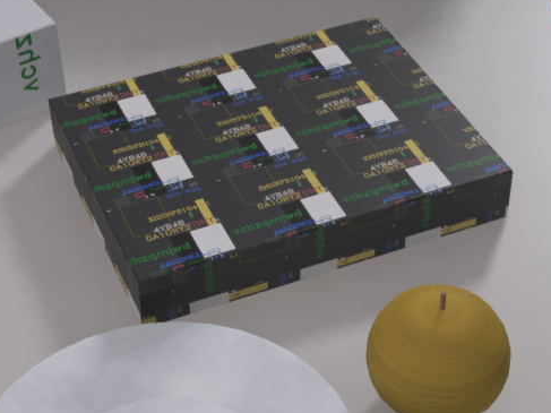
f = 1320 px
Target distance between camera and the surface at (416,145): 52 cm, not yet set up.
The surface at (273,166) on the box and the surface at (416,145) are 8.4 cm apart.
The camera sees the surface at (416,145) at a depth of 75.7 cm.
